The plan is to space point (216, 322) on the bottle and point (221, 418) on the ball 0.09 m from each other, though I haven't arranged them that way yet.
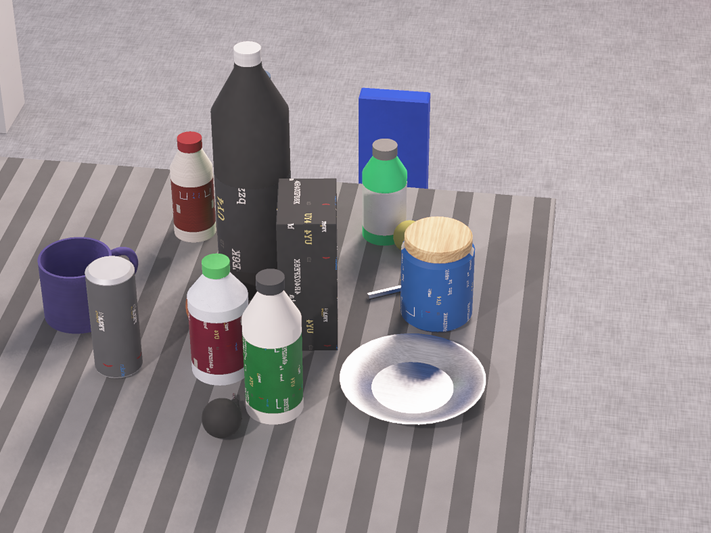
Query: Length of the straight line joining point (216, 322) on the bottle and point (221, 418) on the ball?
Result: ~0.11 m
